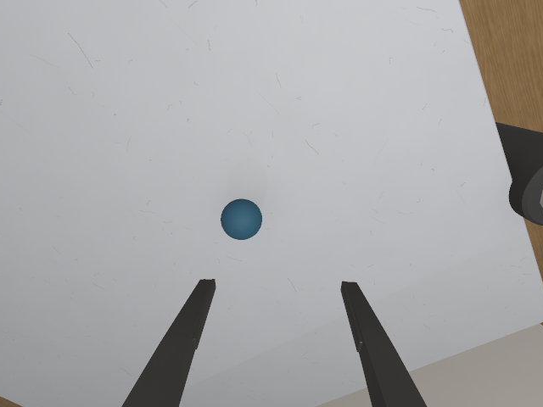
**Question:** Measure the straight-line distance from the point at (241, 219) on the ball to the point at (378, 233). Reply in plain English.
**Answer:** approx 0.17 m

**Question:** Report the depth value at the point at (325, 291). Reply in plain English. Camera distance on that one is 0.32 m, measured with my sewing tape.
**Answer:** You said it's 0.32 m.

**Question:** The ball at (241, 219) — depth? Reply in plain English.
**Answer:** 0.23 m.

